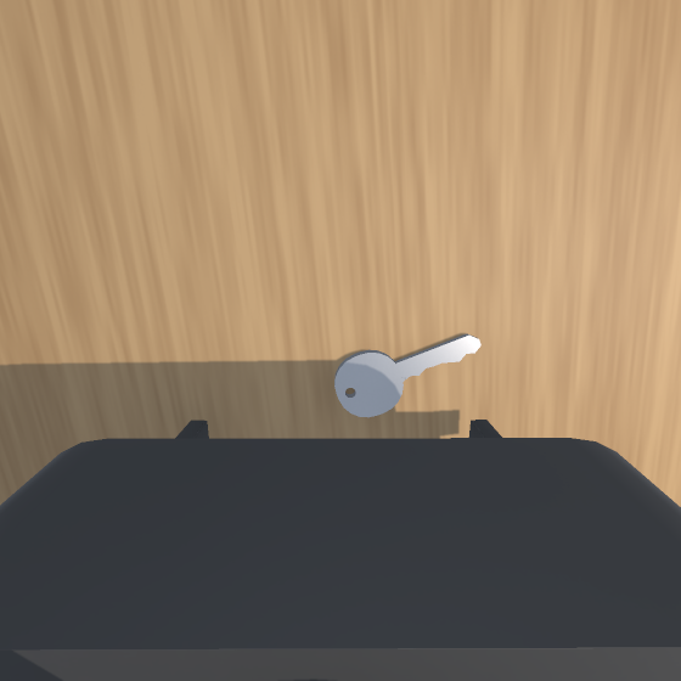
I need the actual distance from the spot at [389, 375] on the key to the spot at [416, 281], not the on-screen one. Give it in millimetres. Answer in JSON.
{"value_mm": 36}
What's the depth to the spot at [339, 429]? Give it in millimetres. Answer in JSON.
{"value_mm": 165}
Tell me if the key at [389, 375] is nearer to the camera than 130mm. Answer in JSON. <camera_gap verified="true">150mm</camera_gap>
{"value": false}
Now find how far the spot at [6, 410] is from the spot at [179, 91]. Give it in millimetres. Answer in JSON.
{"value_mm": 125}
